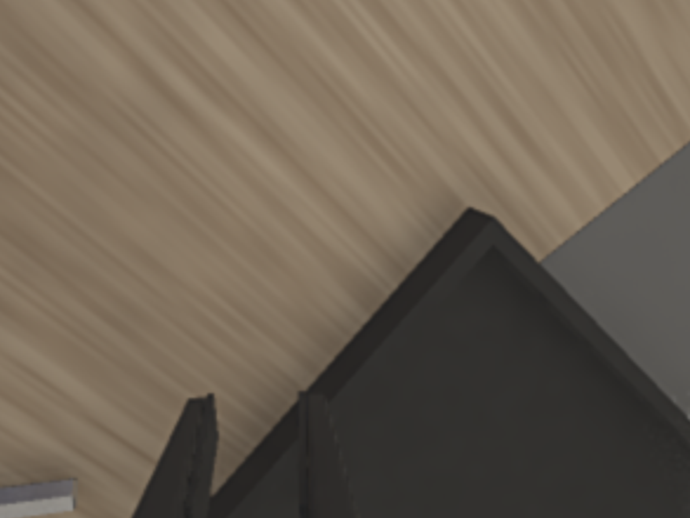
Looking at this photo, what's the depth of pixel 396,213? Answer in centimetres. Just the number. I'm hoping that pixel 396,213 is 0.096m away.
13.8

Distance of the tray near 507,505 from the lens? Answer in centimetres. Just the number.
16.9

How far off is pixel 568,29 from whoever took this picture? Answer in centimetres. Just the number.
13.8

